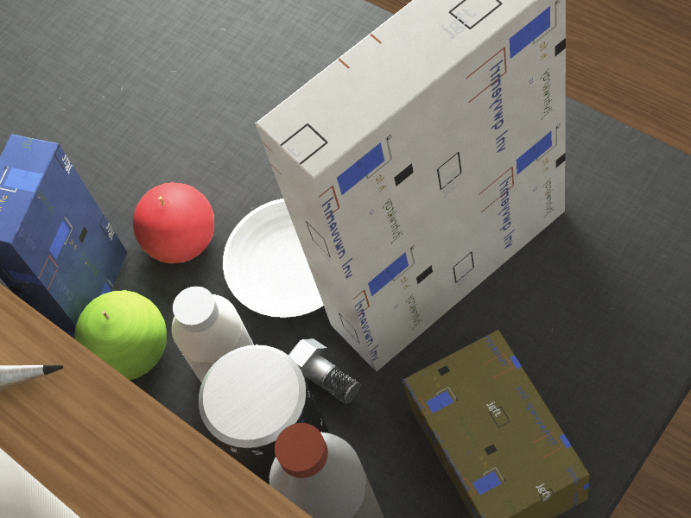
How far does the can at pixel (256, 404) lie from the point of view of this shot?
33.6 inches
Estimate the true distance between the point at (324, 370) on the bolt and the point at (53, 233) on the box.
8.7 inches
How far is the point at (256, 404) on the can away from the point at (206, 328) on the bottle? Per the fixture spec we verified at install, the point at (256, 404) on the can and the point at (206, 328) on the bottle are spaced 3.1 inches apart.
3.1 inches
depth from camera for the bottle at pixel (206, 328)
35.8 inches
